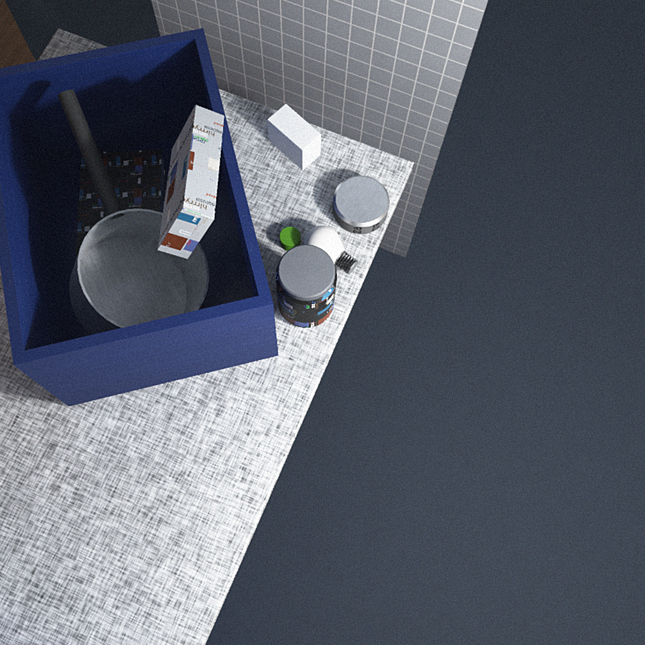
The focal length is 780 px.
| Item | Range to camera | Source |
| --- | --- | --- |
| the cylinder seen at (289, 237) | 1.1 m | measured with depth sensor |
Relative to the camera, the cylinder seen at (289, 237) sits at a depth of 1.1 m.
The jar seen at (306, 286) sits 0.97 m from the camera.
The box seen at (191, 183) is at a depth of 0.87 m.
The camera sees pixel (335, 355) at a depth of 2.02 m.
